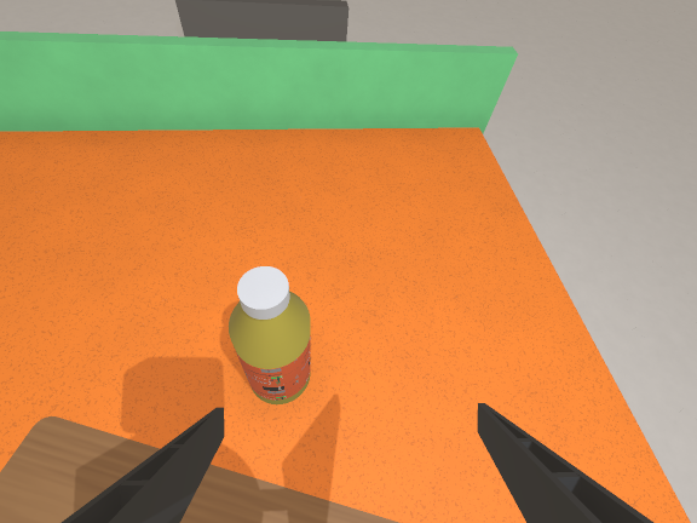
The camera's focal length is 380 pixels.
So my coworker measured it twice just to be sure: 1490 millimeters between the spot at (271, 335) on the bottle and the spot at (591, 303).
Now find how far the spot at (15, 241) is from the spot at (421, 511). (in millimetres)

430 millimeters

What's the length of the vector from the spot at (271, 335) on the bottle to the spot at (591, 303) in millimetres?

1490 millimeters

